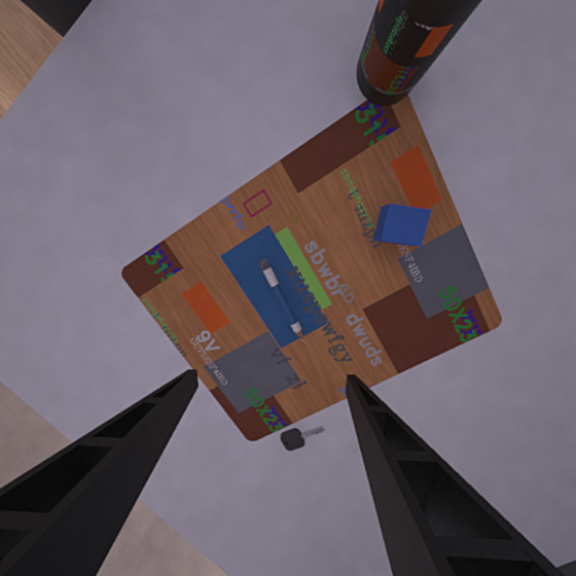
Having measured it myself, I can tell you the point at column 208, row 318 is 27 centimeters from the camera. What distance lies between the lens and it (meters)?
The camera is separated from the point at column 208, row 318 by 0.27 metres.
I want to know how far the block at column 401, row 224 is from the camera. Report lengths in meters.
Measured from the camera, the block at column 401, row 224 is 0.215 metres away.
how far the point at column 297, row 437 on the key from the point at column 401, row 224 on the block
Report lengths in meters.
A string stretched from the point at column 297, row 437 on the key to the point at column 401, row 224 on the block would measure 0.307 metres.
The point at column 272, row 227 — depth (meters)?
The depth of the point at column 272, row 227 is 0.242 metres.
